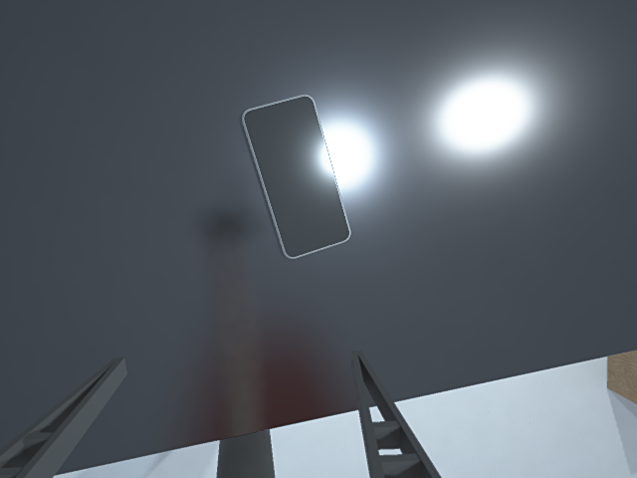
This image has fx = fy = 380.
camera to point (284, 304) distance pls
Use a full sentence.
In camera coordinates, point (284, 304) has a depth of 38.7 cm.
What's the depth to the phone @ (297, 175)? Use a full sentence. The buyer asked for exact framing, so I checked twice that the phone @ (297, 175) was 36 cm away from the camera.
The depth at the phone @ (297, 175) is 36 cm.
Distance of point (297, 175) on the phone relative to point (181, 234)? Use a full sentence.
Going straight from point (297, 175) on the phone to point (181, 234) covers 12 cm.
